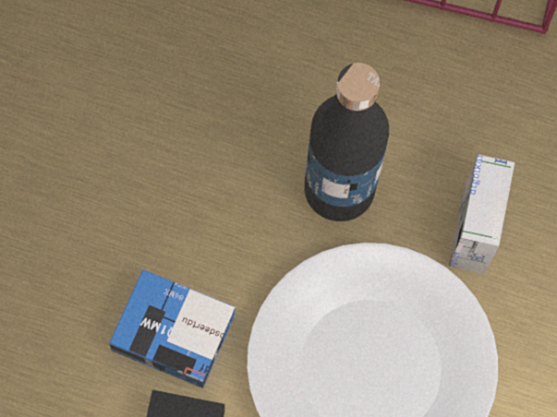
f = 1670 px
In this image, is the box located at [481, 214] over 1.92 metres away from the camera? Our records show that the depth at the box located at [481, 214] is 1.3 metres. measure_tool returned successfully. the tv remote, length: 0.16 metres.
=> no
